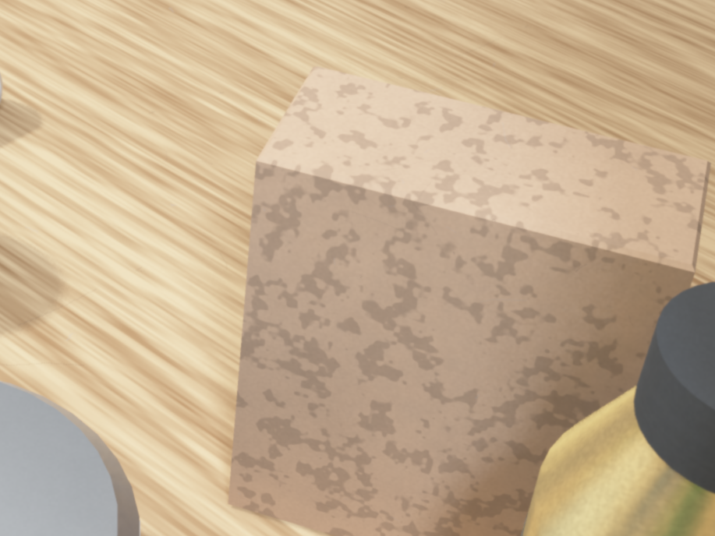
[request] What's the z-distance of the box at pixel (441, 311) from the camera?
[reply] 25.3 centimeters.
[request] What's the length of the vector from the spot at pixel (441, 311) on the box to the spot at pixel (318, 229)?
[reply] 2.6 centimeters.
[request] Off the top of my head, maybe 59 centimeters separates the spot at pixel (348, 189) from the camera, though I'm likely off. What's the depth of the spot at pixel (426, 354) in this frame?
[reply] 26 centimeters.
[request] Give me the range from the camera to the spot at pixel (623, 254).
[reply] 23.5 centimeters.
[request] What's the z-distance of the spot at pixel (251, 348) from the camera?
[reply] 27.1 centimeters.
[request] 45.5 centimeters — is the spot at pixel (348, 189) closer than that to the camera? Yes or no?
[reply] Yes.
